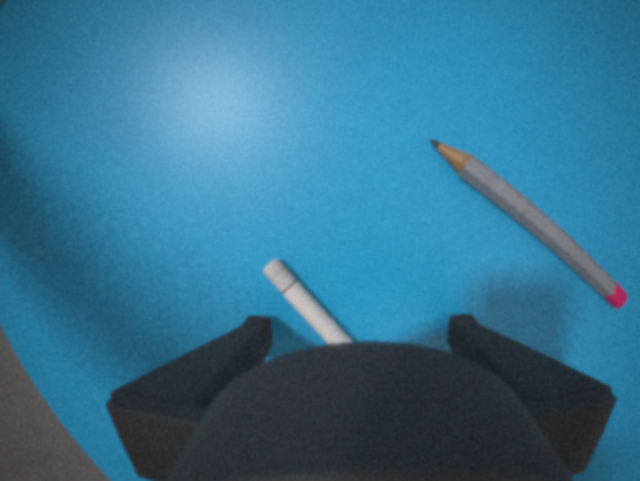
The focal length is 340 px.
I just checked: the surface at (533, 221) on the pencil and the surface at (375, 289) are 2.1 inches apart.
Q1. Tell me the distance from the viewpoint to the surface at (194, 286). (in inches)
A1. 4.3 inches

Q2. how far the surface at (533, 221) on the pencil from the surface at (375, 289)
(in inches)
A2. 2.1 inches

